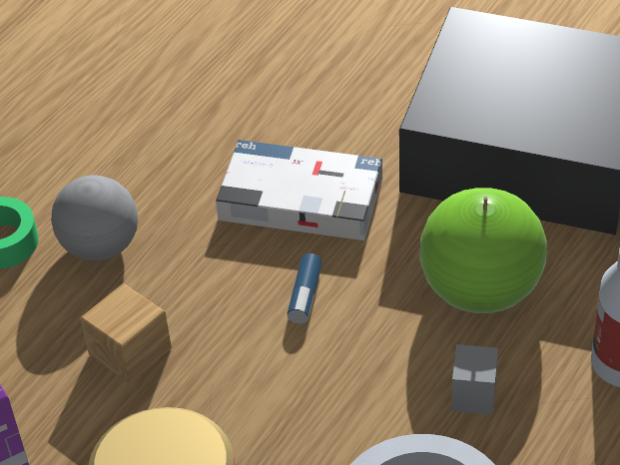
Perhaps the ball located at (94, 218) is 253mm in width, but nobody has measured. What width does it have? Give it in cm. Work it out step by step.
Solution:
Distance from the camera: about 107.6 cm
Edges: (64, 188), (124, 248)
Size in pixels = sqrt((124 - 64)^2 + (248 - 188)^2) = 85 px
Focal length: about 1650 px
Actual size = distance from the camera * size in pixels / focal length = 107.6 * 85 / 1650 = 5.5 cm
